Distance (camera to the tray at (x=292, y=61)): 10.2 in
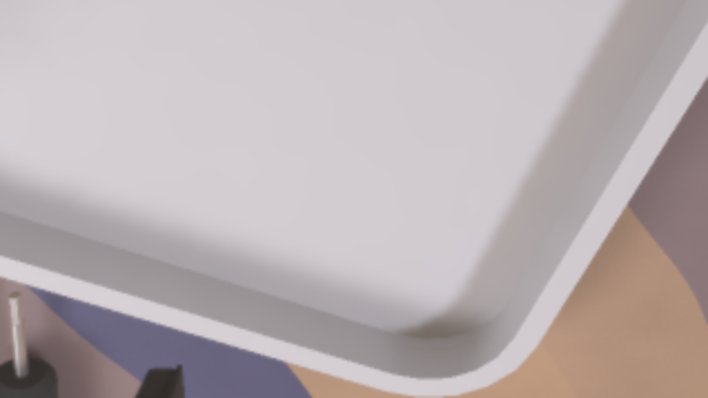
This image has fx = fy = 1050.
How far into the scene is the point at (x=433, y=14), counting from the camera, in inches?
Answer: 9.8
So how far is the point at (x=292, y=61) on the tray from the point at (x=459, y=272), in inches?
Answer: 3.1
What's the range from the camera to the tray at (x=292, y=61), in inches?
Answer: 10.2
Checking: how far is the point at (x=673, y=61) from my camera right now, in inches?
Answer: 9.4
